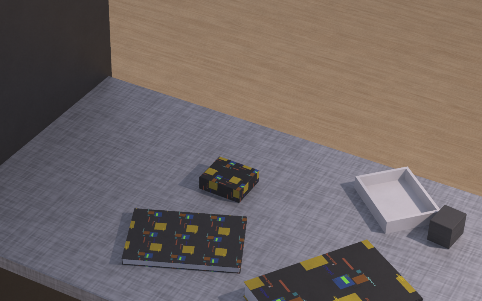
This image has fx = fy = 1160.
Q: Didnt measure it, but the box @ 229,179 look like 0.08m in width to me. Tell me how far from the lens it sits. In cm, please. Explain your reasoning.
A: True size ~ 9.2 cm
Edge pixels: (205, 170), (252, 188)
Size in pixels = sqrt((252 - 205)**2 + (188 - 170)**2) = 50 px
Distance = focal length * true size / size in pixels = 1160 * 9.2 / 50 = 213.4 cm
